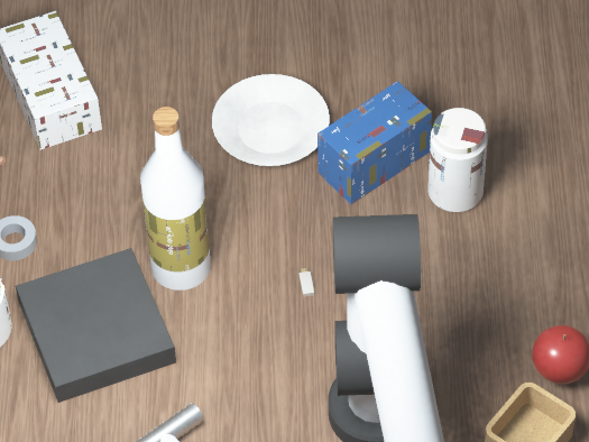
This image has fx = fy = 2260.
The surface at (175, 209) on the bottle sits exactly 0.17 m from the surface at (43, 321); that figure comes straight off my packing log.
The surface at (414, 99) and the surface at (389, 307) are 0.36 m apart.
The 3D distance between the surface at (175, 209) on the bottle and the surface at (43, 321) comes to 0.17 m.
